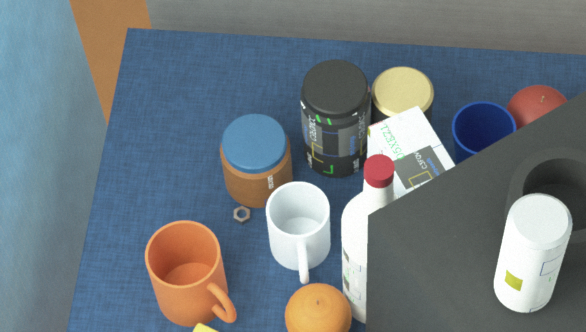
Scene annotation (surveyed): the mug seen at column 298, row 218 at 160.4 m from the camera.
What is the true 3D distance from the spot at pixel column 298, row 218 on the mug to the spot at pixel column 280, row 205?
5 cm.
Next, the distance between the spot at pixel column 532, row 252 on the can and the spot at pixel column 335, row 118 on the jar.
47.4 cm.
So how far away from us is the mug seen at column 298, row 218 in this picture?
Roughly 160.4 cm. The 160.4 m figure must have the wrong number or unit.
